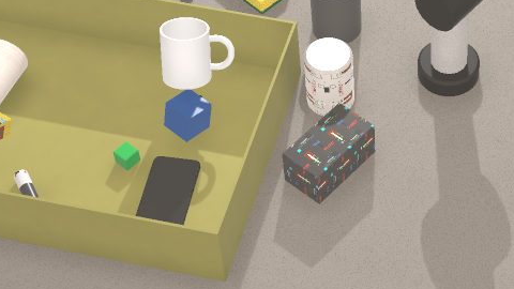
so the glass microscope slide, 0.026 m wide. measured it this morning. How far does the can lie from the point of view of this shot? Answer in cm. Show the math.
Real size ~ 7.1 cm
Endpoints: (305, 78), (352, 74)
Size in the image = sqrt((352 - 305)**2 + (78 - 74)**2) = 47 px
Focal length ~ 1470 px
Distance = focal length * real size / size in the image = 1470 * 7.1 / 47 = 222.1 cm
